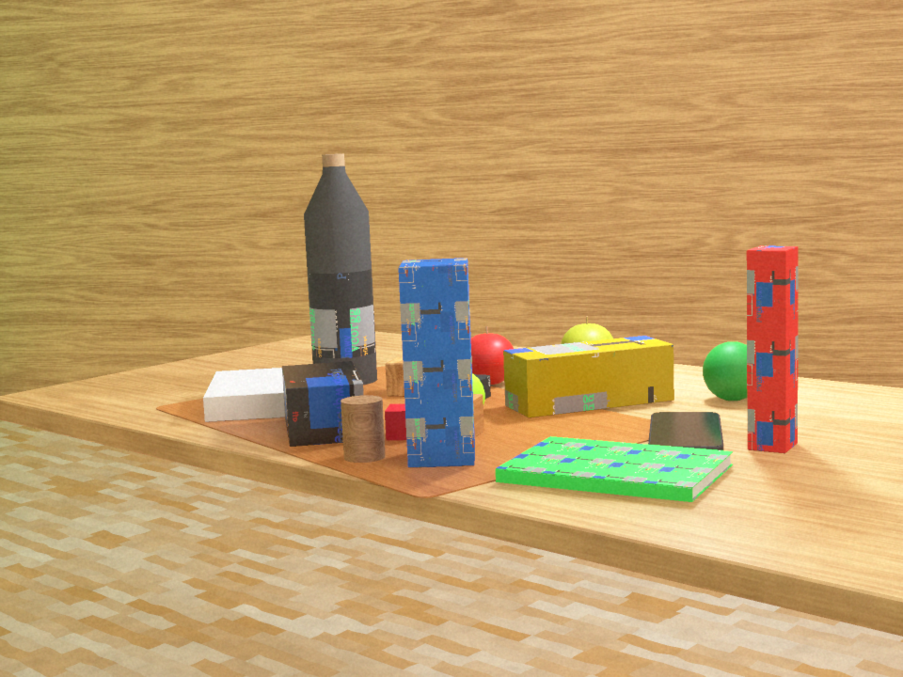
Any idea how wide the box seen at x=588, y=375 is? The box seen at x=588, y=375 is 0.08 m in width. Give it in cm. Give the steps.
True span ~ 8.0 cm (from the question)
Answer: 8.0 cm
